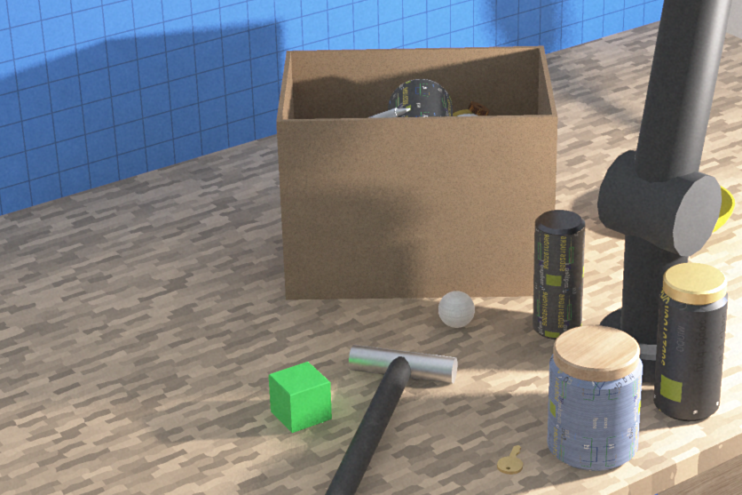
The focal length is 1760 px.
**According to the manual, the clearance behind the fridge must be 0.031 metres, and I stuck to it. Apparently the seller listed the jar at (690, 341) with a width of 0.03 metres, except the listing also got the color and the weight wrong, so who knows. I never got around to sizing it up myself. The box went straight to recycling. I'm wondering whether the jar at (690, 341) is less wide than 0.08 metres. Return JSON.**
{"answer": true}

